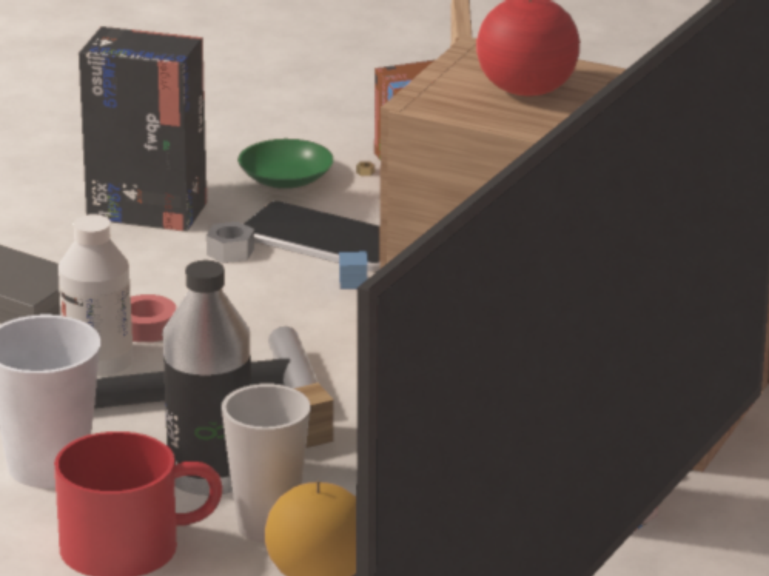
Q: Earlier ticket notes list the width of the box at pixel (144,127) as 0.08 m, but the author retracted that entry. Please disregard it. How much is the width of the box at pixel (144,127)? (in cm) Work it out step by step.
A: Depth ≈ 271.9 cm
Opposite edges: (82, 130), (203, 127)
Apparent size = sqrt((203 - 82)^2 + (130 - 127)^2) = 121 px
Focal length ≈ 3010 px
Actual size = depth * apparent size / focal length = 271.9 * 121 / 3010 = 10.9 cm
